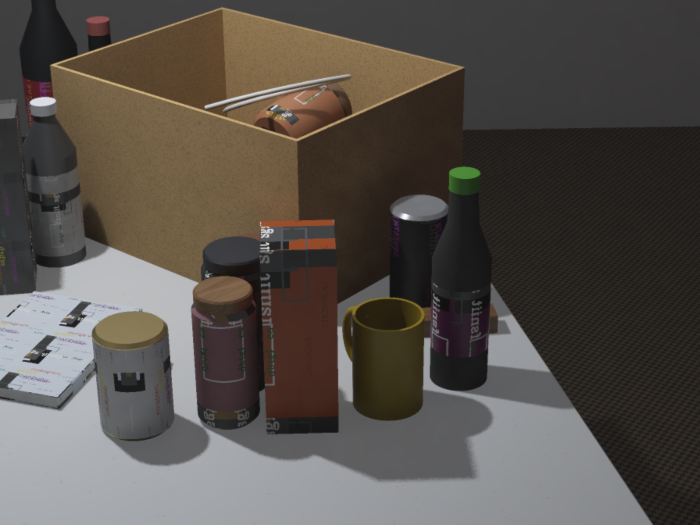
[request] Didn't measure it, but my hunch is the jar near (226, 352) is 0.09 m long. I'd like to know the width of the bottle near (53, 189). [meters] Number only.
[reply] 0.06
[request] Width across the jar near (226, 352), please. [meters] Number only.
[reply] 0.06
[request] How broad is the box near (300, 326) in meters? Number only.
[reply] 0.07
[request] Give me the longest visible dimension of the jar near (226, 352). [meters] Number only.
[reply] 0.15
